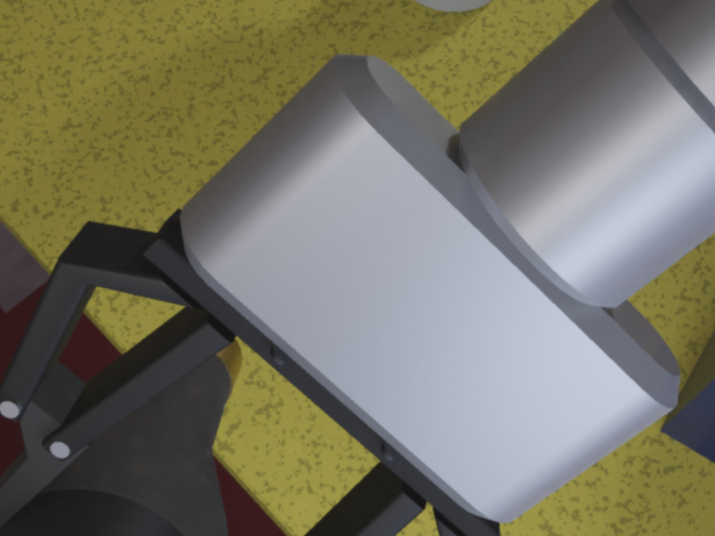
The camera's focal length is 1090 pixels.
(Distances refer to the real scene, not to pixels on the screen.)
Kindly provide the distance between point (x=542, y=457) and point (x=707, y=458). ~41.9 cm
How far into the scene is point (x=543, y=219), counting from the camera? ~20.4 cm
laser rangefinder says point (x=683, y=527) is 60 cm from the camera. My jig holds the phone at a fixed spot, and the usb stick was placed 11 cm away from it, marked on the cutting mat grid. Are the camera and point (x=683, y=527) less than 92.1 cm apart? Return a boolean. true
